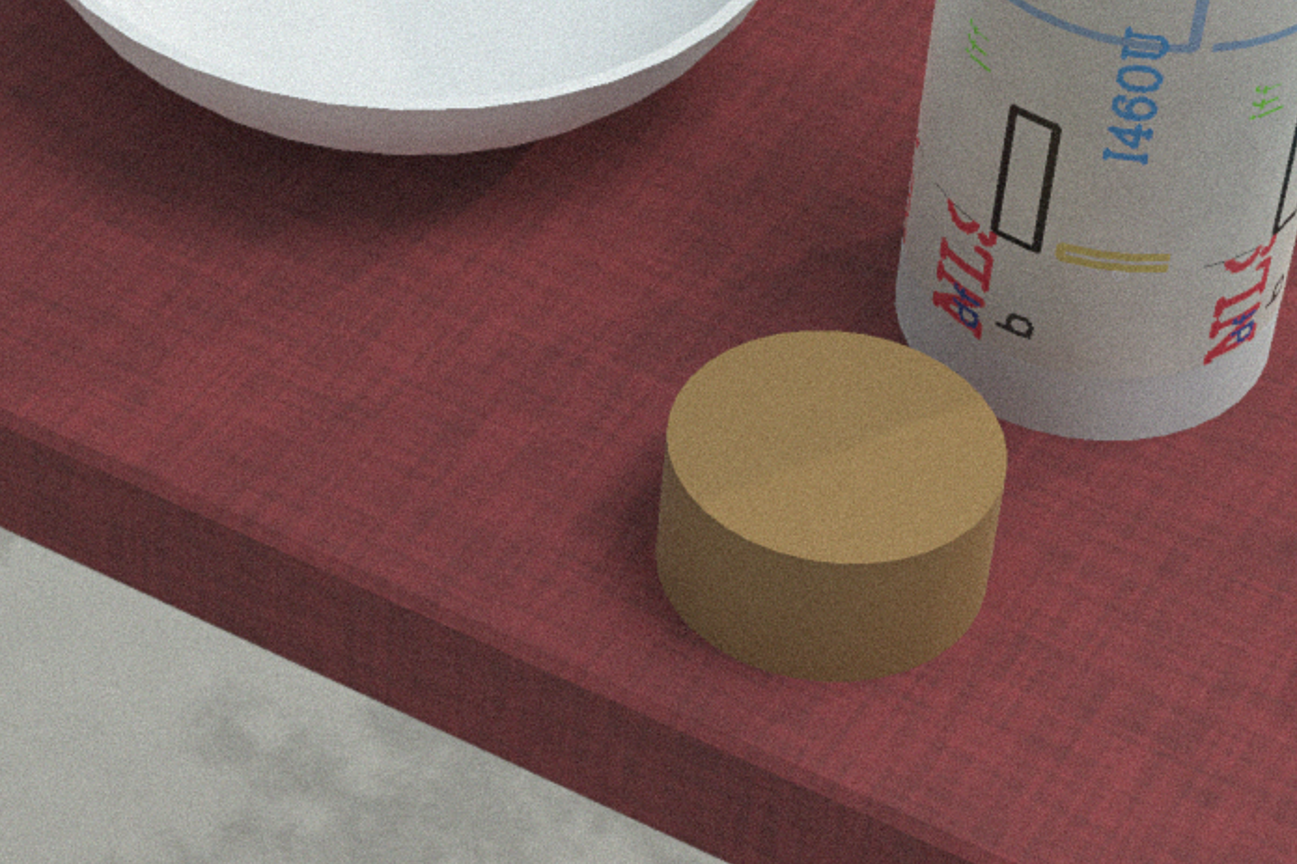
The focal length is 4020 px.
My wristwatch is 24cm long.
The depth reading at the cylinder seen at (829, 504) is 66cm.
